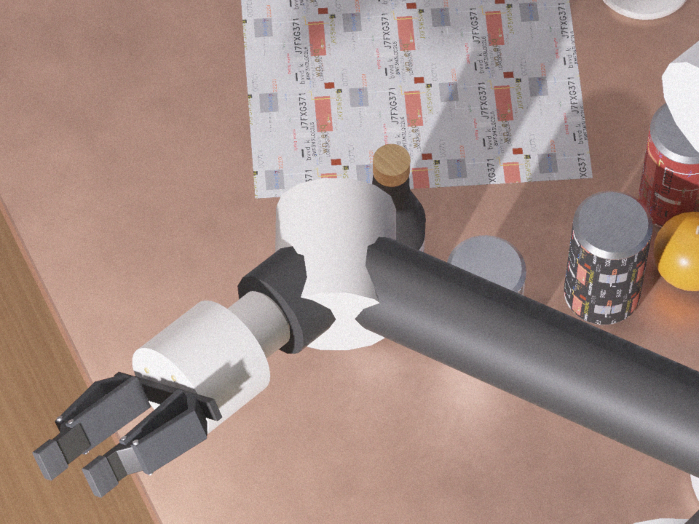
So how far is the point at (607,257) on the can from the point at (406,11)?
0.38 m
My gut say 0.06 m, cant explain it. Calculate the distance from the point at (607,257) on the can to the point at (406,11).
0.38 m
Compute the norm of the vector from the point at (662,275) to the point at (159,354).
0.58 m
